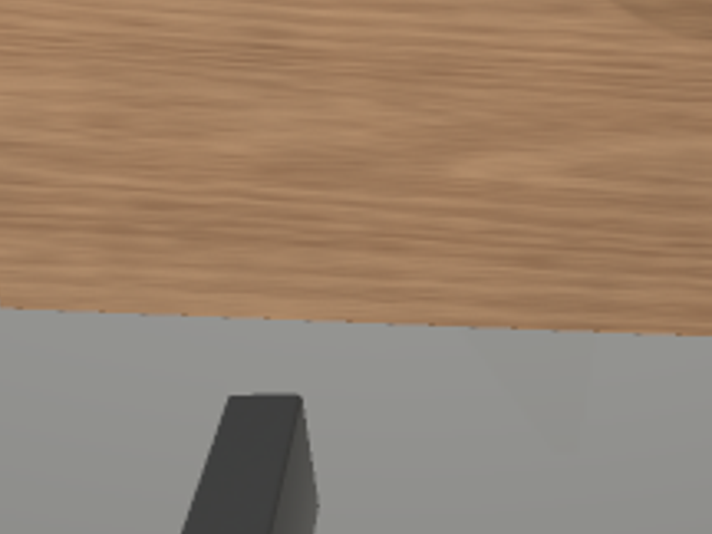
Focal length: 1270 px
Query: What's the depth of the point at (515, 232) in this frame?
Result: 56 centimeters.
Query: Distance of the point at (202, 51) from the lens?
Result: 51.4 centimeters.
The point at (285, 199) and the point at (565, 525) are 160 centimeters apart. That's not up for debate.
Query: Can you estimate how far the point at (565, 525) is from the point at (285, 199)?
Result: 160 centimeters.
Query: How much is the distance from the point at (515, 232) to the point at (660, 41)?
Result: 10.8 centimeters.
